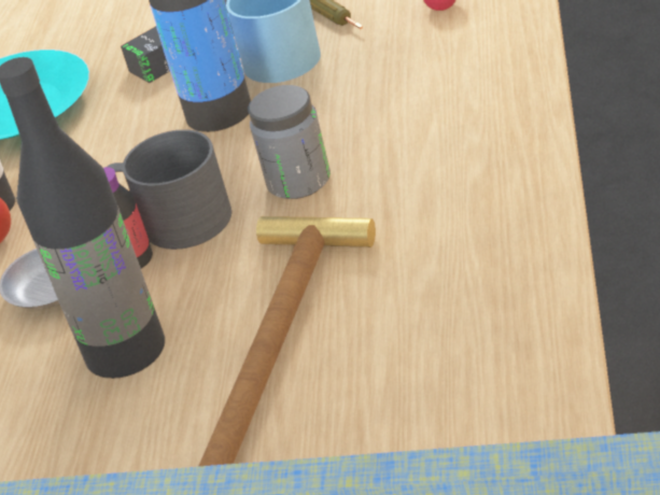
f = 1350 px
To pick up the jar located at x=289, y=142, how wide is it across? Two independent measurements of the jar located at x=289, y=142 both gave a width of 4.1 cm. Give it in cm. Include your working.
Physical size = 4.1 cm, as given
No estimate is needed, so the answer is 4.1 cm.
